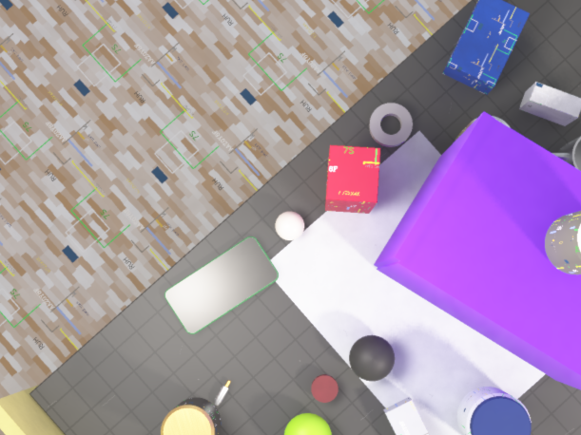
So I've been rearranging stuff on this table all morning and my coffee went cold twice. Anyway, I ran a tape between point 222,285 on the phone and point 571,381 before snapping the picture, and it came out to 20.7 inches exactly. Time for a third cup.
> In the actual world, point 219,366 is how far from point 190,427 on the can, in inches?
About 5.4 inches.
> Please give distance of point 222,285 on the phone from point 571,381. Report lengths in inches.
20.7 inches.
